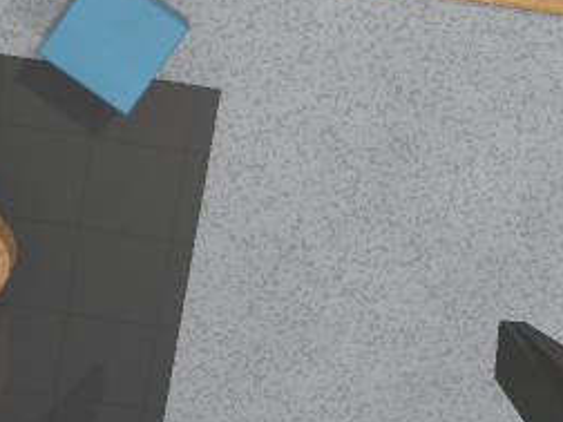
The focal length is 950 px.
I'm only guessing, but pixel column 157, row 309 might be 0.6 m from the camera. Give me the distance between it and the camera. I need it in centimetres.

44.7 centimeters

